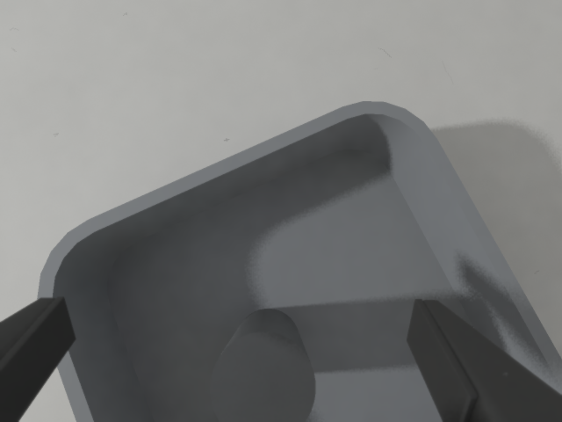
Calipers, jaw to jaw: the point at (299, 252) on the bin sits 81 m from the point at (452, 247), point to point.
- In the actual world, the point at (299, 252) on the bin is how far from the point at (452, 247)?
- About 81 millimeters, going by the photo. Is 81 m a typo?
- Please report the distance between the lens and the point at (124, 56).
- 229 millimeters
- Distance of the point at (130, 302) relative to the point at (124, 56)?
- 153 millimeters
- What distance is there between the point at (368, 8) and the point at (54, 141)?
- 216 millimeters
